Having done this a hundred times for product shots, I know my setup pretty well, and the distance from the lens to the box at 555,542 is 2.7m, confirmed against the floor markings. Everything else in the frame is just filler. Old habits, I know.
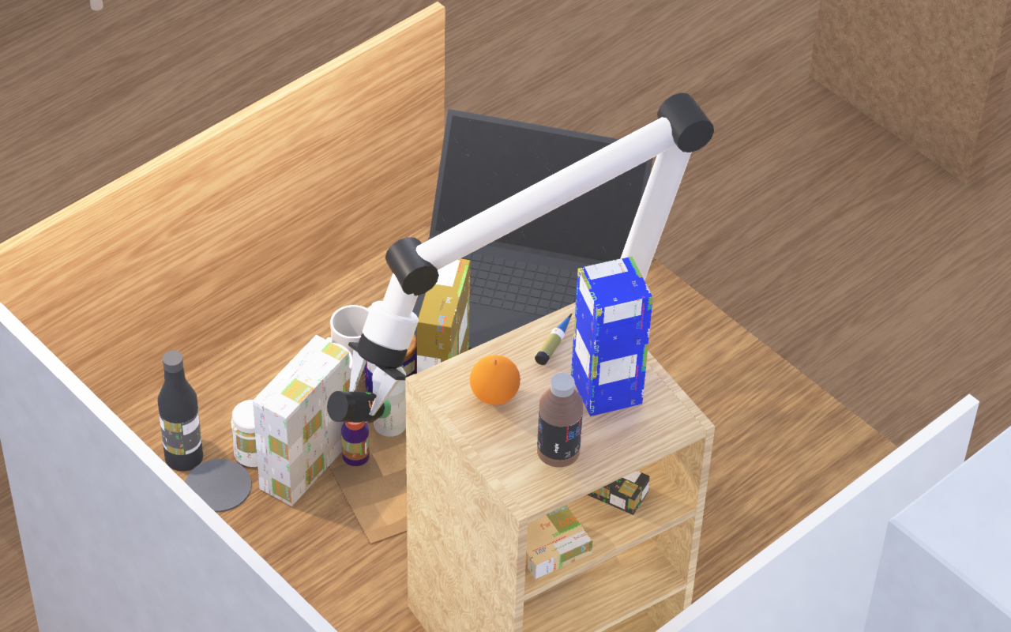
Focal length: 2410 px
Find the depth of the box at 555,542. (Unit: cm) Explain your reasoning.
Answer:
Distance from the camera: about 270.0 cm, as given
Answer: 270.0 cm
